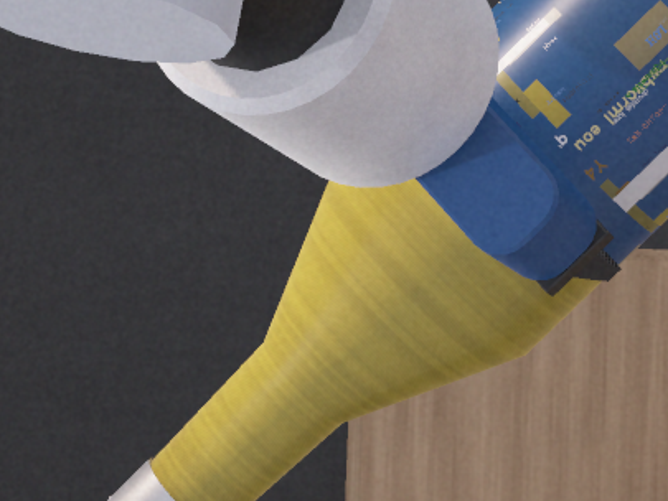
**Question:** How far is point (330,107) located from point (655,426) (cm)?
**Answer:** roughly 53 cm

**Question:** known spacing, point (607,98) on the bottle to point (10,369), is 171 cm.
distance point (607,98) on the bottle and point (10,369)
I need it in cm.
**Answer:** 171 cm

